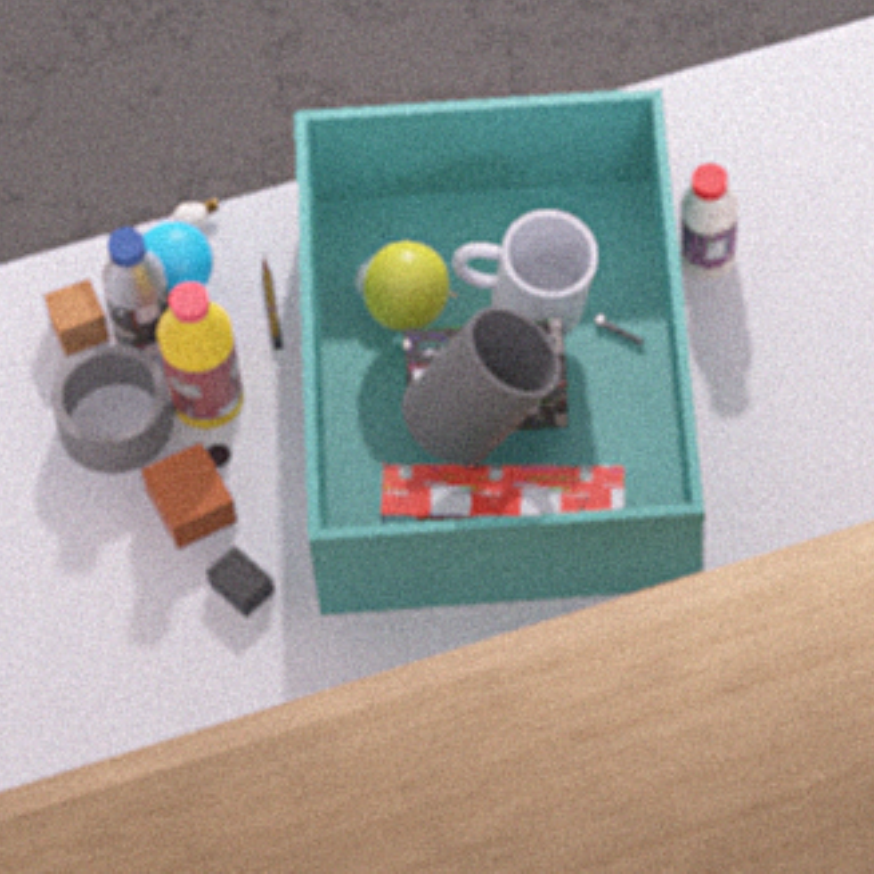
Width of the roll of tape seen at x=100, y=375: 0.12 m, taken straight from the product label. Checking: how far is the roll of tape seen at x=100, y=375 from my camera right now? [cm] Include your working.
Actual span ~ 12.0 cm (as stated)
Opposite edges: (57, 420), (167, 398)
Apparent span = sqrt((167 - 57)**2 + (420 - 398)**2) = 112 px
Focal length ~ 3670 px
Distance from the camera = focal length * actual span / apparent span = 3670 * 12.0 / 112 = 393.2 cm
